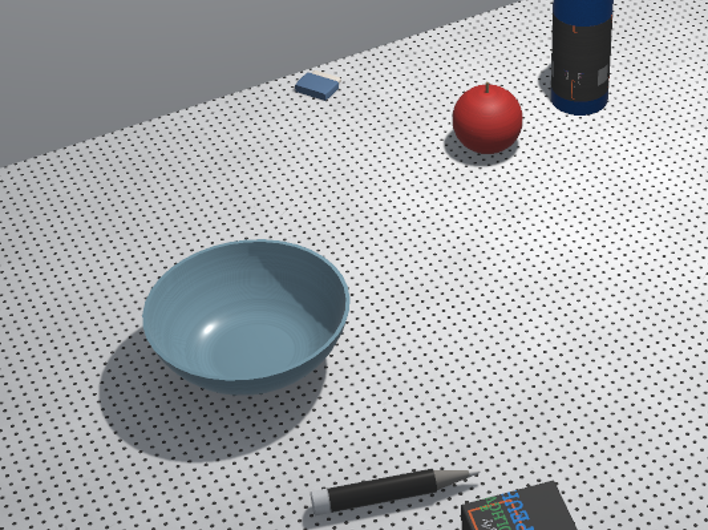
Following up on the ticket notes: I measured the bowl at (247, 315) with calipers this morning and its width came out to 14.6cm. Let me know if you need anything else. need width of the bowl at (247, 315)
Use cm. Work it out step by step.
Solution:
Actual size = 14.6 cm (given)
No estimate is needed, so the answer is 14.6 cm.
